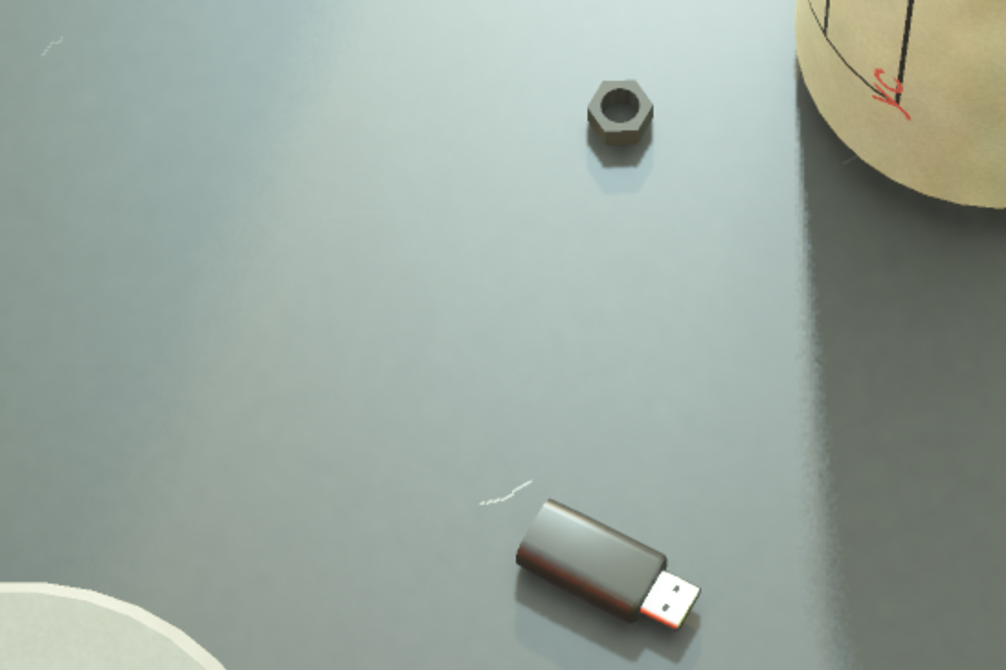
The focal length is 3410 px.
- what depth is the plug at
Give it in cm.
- 53.8 centimeters
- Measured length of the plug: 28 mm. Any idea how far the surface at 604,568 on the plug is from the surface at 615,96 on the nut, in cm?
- 8.7 centimeters
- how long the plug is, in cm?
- 2.8 centimeters
